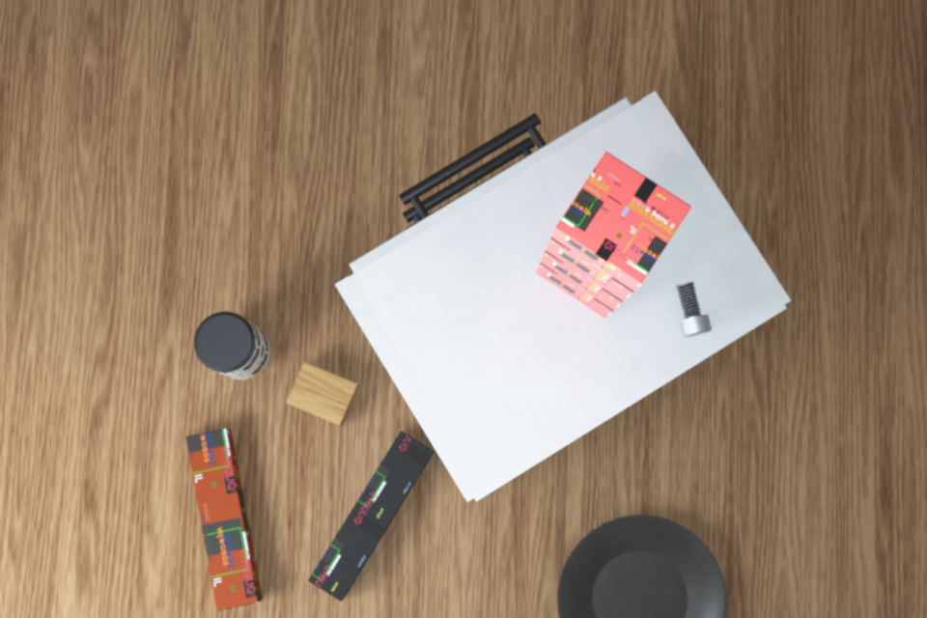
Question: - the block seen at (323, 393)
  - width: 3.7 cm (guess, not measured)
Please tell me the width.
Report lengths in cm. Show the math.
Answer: Distance ≈ 151.6 cm
Edge pixels: (294, 381), (350, 405)
Span in the image = √((350 - 294)² + (405 - 381)²) = 61 px
Focal length ≈ 1340 px
True span = distance · span in the image / focal length = 151.6 · 61 / 1340 = 6.9 cm
